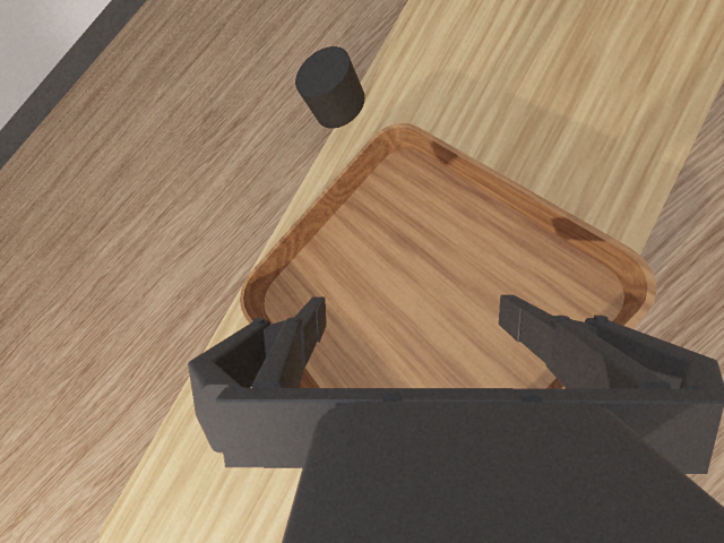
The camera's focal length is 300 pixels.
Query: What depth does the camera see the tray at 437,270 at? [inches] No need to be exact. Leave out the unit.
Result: 9
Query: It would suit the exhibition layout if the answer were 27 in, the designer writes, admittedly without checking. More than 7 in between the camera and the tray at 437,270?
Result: yes
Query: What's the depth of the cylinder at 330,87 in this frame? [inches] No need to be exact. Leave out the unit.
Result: 10
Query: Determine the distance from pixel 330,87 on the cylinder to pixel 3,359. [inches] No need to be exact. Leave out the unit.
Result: 22
